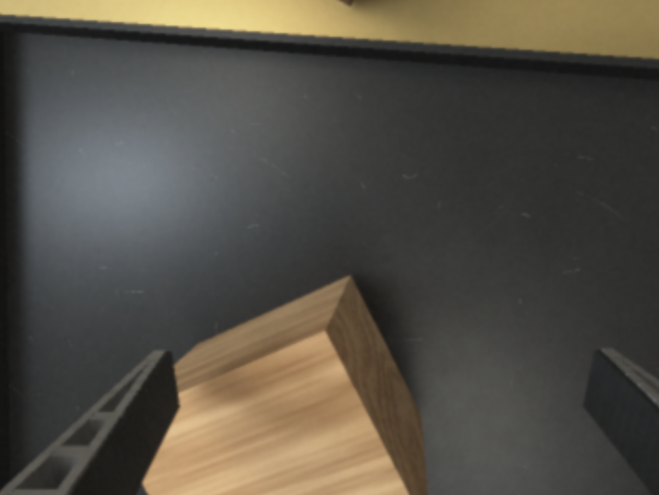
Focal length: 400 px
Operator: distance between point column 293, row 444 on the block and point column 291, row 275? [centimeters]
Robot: About 5.9 cm.
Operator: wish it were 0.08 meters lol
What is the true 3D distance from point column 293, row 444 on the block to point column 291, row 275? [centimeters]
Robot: About 5.9 cm.
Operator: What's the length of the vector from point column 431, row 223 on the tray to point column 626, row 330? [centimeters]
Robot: About 7.2 cm.
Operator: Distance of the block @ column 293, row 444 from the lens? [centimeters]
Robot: About 10.7 cm.
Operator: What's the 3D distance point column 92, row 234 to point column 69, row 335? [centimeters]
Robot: About 4.6 cm.
